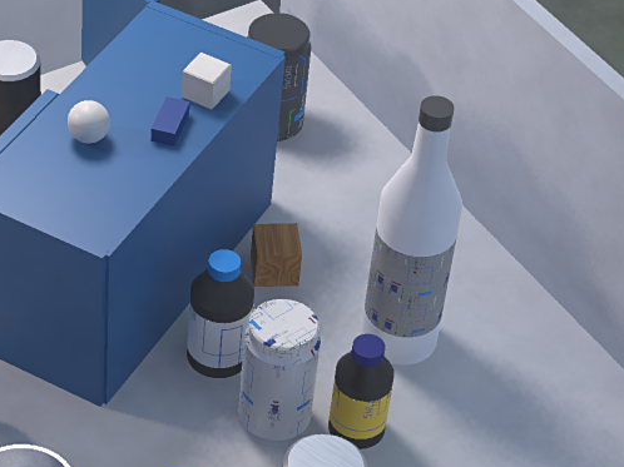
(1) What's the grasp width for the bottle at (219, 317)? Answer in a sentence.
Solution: The bottle at (219, 317) measures 0.06 m across.
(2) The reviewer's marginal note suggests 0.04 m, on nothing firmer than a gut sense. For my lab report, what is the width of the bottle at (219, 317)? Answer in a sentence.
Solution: In reality, the bottle at (219, 317) is 0.06 m wide.
